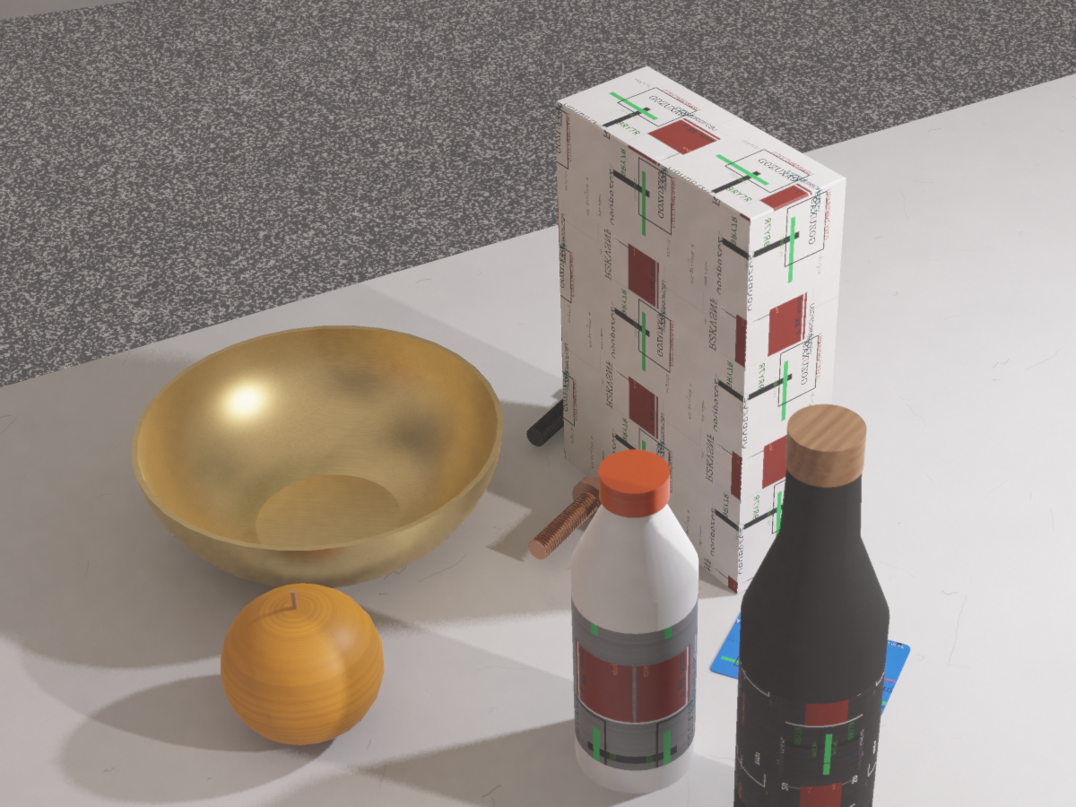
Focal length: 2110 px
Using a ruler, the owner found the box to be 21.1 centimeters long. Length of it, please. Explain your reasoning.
Physical size ~ 21.1 cm (as stated)
There's nothing to calculate: the length is 21.1 cm.
